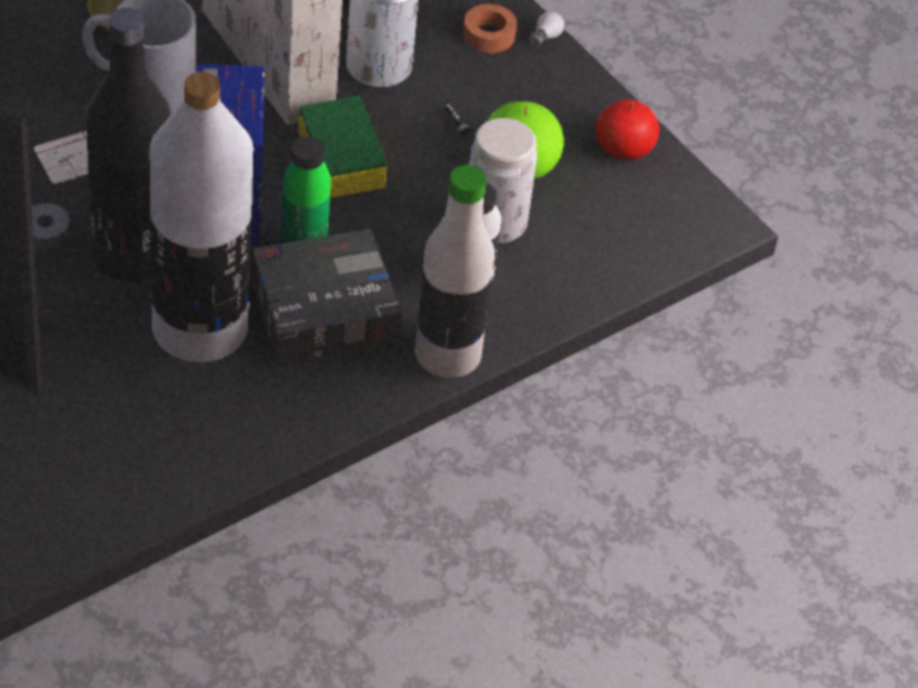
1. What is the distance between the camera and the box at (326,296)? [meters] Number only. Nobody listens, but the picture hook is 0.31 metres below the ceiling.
2.34
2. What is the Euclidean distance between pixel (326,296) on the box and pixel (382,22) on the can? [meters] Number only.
0.32
